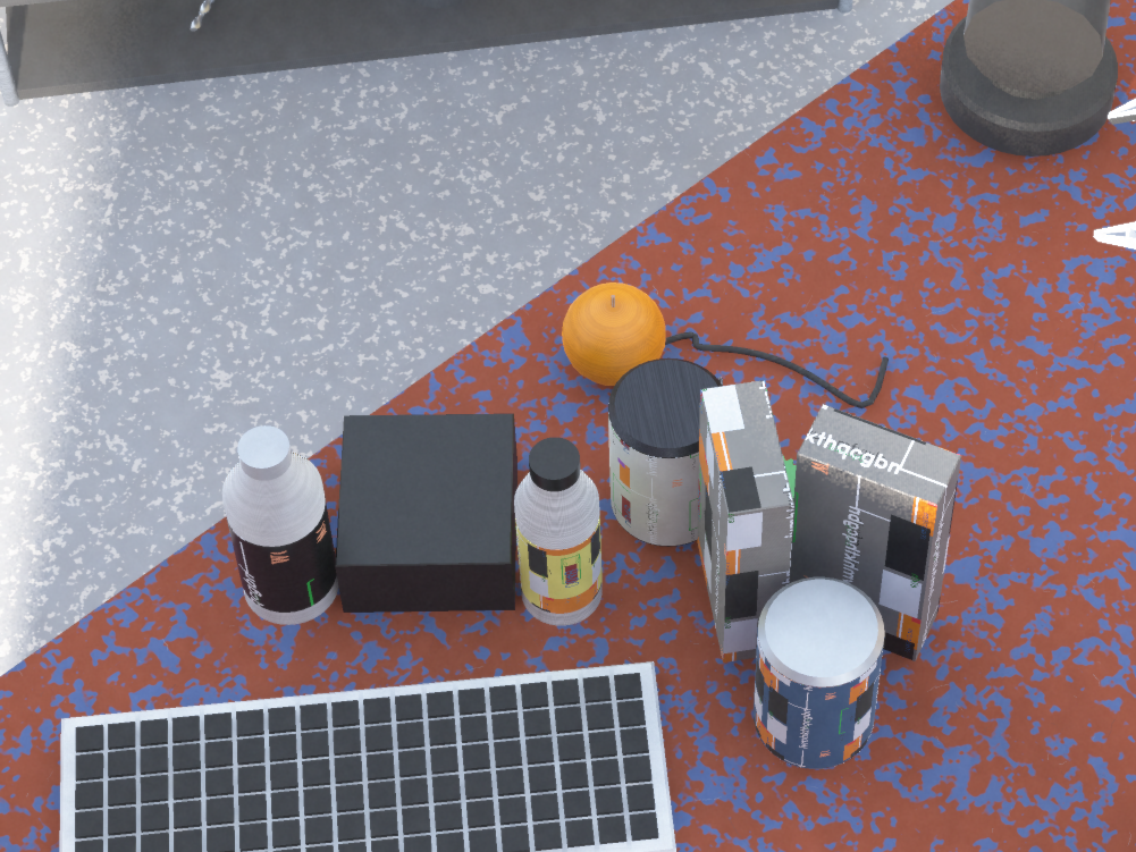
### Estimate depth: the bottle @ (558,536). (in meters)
1.73 metres.

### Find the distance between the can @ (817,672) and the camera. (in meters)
1.68 metres.

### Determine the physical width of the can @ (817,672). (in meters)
0.07 metres.

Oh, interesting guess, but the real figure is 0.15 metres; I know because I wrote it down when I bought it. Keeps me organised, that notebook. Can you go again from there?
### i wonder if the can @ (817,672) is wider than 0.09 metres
Yes.

